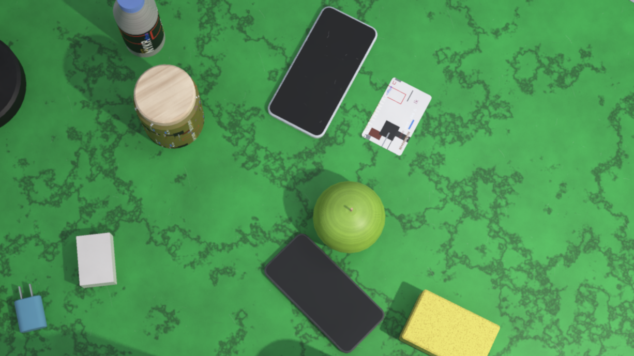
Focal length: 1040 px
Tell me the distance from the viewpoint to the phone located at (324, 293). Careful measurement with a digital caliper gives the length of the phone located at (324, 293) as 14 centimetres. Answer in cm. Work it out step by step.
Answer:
True size ~ 14.0 cm (your figure)
Opposite edges: (281, 250), (366, 335)
Size in the image = sqrt((366 - 281)**2 + (335 - 250)**2) = 120 px
Depth = focal length * true size / size in the image = 1040 * 14.0 / 120 = 121.3 cm
